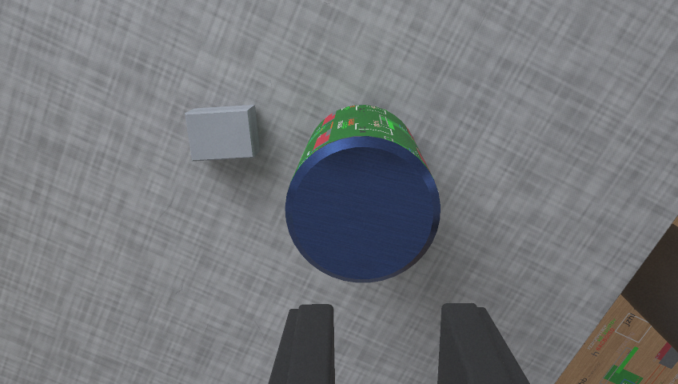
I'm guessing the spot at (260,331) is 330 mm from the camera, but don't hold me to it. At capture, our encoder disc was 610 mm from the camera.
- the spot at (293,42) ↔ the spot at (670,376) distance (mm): 1503
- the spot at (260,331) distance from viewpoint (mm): 391
